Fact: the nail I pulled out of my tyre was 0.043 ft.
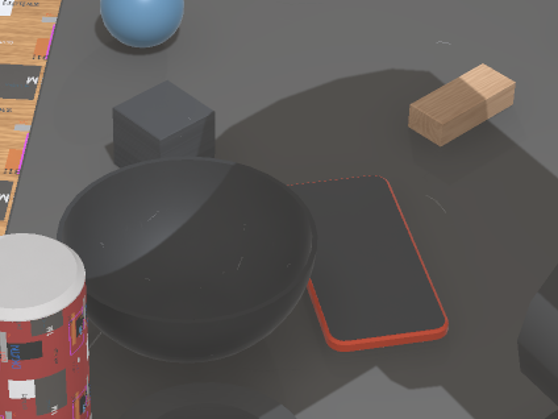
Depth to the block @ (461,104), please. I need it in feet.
4.4 ft.

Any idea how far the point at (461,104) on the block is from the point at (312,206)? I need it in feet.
0.4 ft.

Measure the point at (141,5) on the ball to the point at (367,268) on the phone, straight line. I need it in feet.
0.9 ft.

